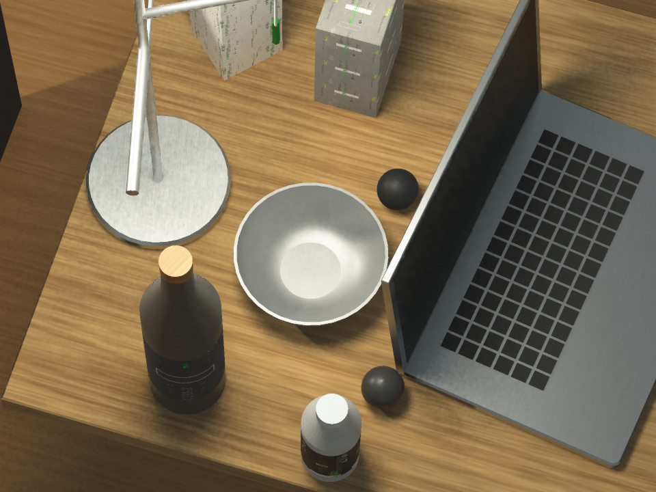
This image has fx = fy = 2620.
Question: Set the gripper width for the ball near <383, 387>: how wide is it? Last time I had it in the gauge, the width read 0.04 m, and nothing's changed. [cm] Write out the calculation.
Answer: Physical span ≈ 4.0 cm (from the question)
No estimate is needed, so the answer is 4.0 cm.
